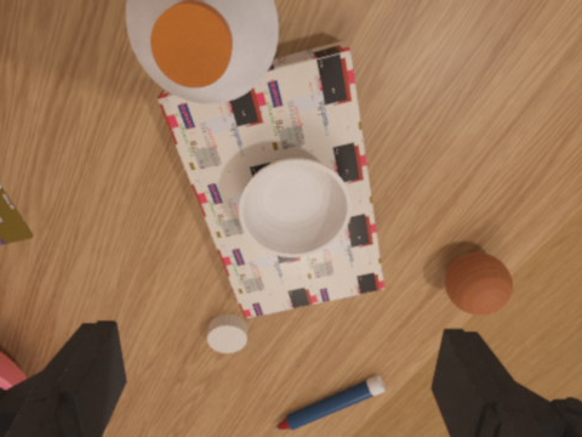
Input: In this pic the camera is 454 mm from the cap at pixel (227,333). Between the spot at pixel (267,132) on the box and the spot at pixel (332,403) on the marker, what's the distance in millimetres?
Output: about 368 mm
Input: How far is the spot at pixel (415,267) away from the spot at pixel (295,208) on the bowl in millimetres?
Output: about 166 mm
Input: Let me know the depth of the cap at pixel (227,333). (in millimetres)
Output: 454 mm
